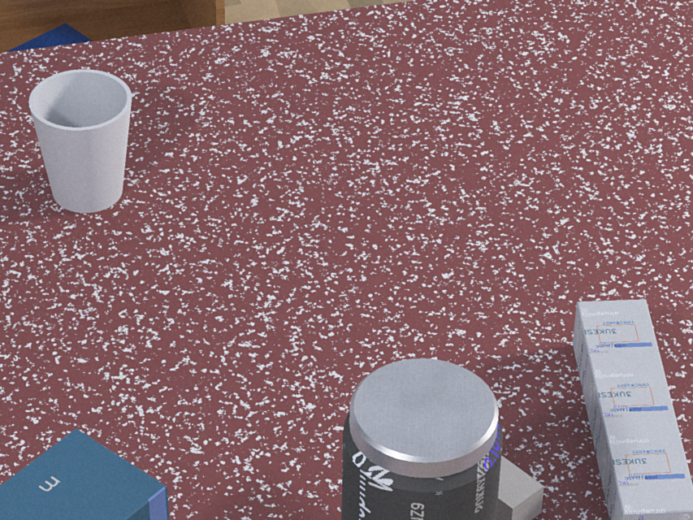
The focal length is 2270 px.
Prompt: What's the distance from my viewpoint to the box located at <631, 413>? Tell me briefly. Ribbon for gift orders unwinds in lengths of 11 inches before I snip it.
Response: Close to 52.5 inches.

